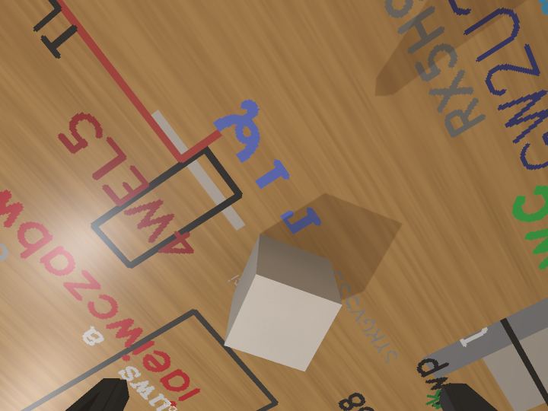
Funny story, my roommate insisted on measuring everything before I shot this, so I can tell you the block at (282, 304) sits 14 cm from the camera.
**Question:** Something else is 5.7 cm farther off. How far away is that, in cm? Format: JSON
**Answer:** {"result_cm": 19.7}

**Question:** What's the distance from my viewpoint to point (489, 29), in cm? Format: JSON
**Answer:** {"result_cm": 13.8}

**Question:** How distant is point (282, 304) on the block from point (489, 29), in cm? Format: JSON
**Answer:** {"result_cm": 12.5}

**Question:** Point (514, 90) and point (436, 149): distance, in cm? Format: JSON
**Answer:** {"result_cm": 3.5}

